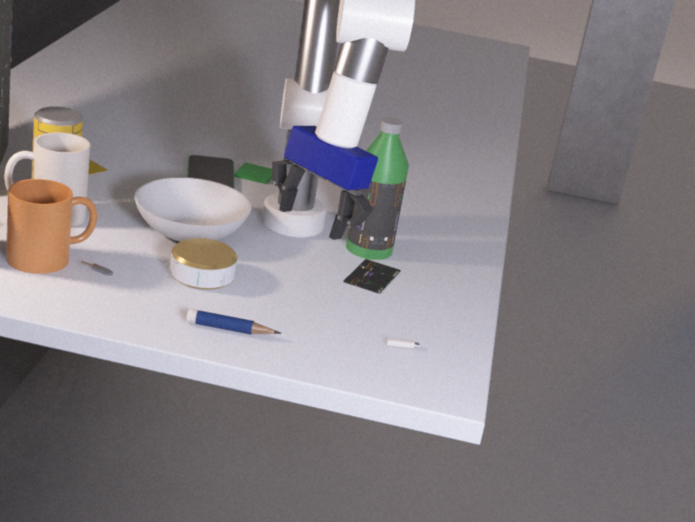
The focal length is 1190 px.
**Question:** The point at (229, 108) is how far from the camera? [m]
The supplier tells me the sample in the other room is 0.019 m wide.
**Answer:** 2.13 m

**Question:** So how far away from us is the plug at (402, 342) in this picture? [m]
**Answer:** 1.45 m

